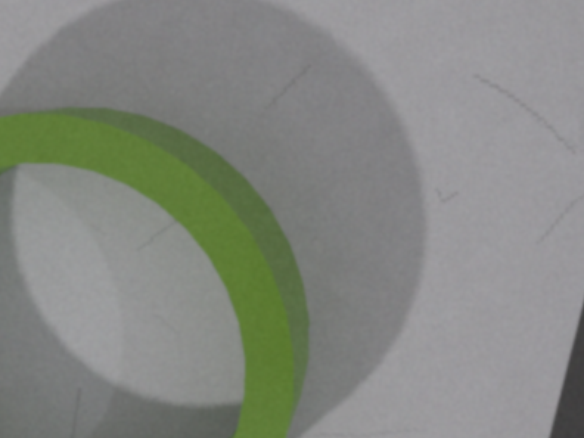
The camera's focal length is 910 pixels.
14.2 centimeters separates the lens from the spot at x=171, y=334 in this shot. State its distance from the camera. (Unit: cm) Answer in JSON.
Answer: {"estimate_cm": 14.2}
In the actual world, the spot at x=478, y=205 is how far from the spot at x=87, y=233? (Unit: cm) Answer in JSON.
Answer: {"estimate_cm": 6}
